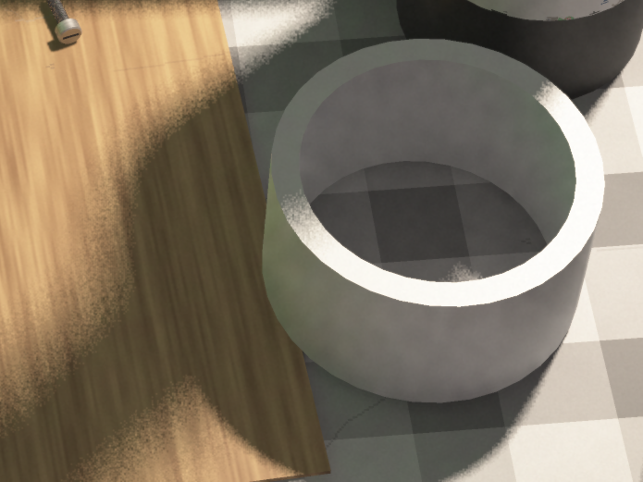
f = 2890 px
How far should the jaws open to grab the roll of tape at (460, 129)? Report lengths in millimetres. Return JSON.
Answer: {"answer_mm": 88}
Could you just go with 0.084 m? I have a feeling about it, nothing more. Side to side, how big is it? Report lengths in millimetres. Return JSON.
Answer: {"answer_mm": 88}
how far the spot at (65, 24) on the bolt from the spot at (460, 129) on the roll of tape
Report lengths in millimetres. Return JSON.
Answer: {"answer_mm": 125}
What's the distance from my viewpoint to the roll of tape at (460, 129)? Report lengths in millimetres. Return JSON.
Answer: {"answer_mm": 838}
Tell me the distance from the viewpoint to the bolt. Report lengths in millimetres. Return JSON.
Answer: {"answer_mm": 876}
